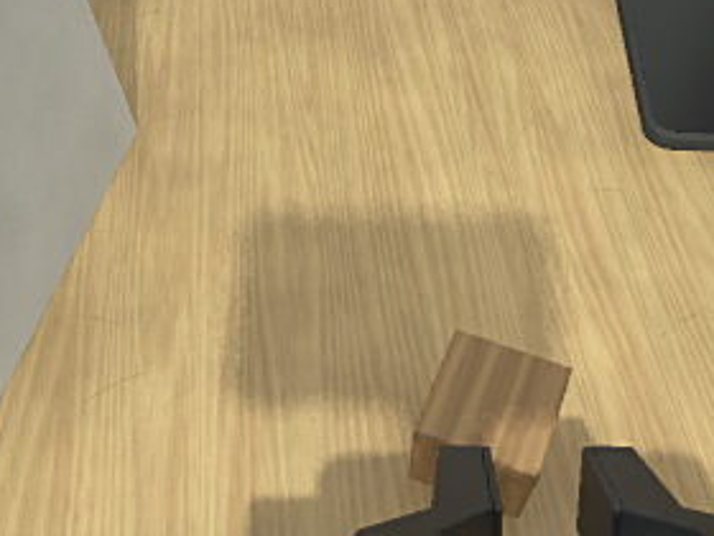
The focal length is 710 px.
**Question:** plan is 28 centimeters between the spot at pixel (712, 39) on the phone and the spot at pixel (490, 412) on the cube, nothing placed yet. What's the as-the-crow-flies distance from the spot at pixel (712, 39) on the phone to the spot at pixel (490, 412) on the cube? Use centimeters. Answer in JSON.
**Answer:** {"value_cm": 20.7}

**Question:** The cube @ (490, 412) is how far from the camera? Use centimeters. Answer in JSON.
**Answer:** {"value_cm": 16.7}

